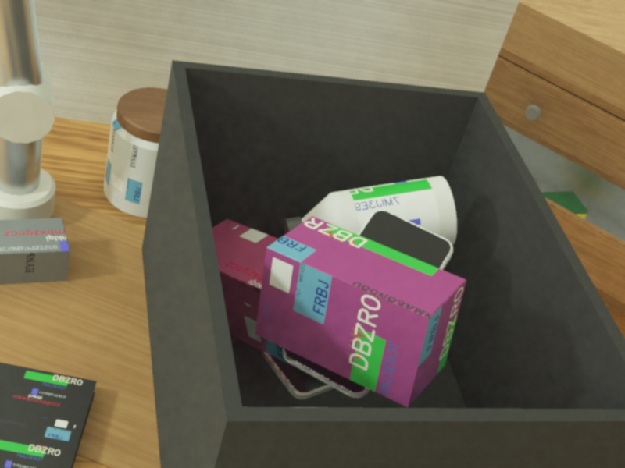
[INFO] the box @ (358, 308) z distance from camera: 69.6 cm
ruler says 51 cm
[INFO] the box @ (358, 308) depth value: 51 cm
